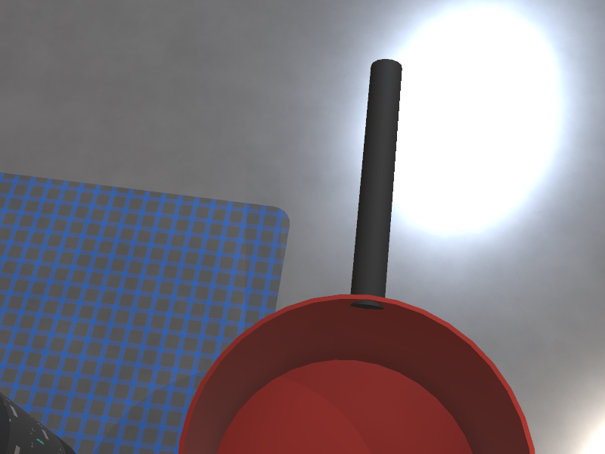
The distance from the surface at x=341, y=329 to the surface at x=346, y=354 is 49 millimeters.
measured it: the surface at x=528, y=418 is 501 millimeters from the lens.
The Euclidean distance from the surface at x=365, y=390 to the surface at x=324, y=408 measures 31 millimeters.
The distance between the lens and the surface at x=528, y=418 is 501 millimeters.
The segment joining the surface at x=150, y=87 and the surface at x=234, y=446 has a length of 314 millimeters.
